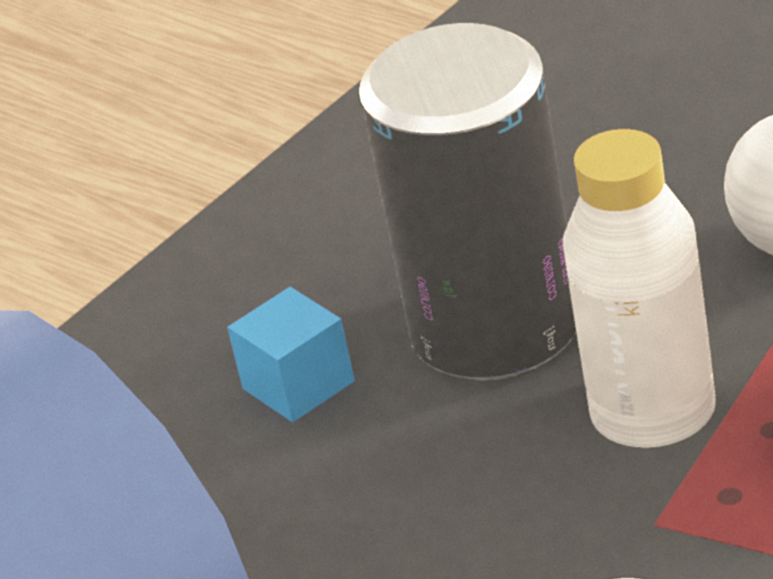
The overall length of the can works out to 133 millimetres.
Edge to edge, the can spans 65 millimetres.
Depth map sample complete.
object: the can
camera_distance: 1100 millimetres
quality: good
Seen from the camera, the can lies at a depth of 1100 millimetres.
